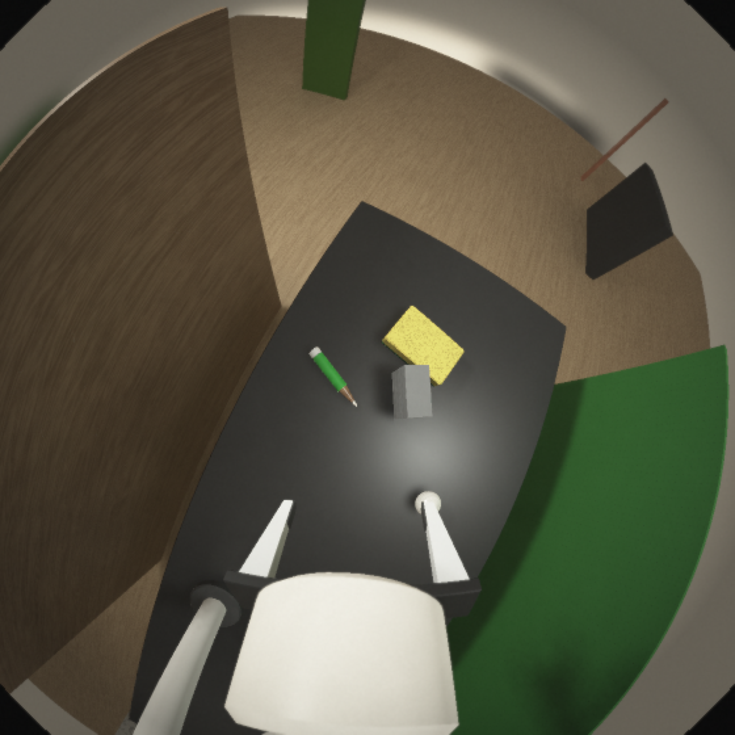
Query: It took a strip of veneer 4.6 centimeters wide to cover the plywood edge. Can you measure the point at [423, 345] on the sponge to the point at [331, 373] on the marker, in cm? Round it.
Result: Approximately 14 centimeters.
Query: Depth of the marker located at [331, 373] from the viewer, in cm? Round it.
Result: About 43 centimeters.
